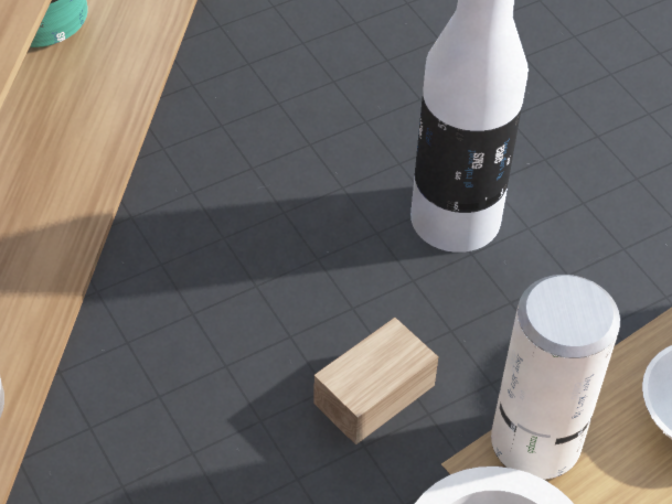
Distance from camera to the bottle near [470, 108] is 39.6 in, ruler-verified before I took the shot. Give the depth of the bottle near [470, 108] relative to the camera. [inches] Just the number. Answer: 39.6
